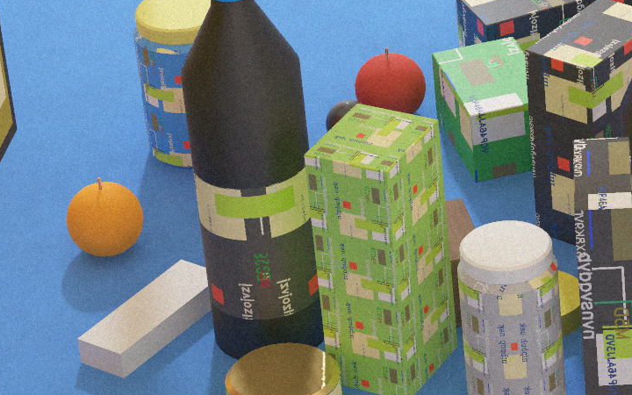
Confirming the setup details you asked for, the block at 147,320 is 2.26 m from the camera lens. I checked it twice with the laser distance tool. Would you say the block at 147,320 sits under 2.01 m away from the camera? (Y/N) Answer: N
